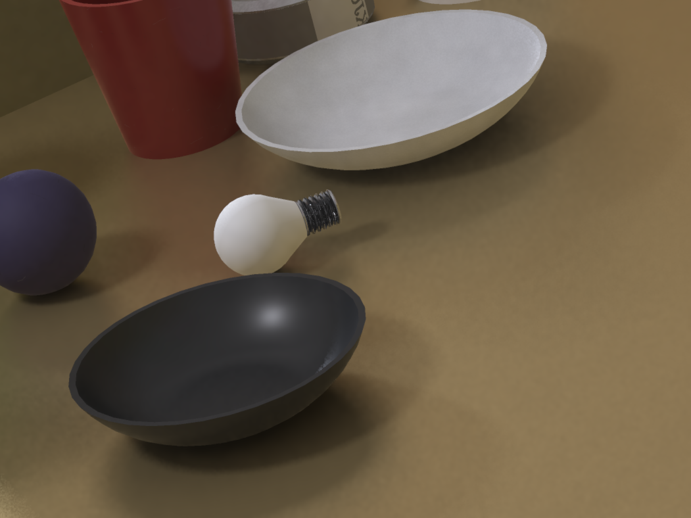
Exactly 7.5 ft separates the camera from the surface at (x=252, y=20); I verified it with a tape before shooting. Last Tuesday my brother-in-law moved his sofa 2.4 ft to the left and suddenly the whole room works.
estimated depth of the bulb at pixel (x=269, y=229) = 6.6 ft
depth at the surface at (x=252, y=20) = 7.5 ft
